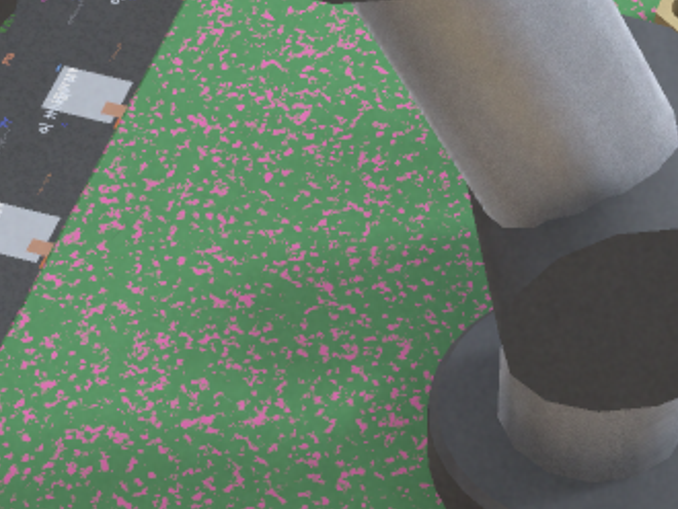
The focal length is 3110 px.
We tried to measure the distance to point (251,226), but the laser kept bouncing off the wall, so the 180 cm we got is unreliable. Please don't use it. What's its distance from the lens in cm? 147.1 cm or so.
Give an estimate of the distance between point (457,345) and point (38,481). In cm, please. Around 19.4 cm, point to point.
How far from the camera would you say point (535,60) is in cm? Roughly 113.2 cm from the viewpoint.
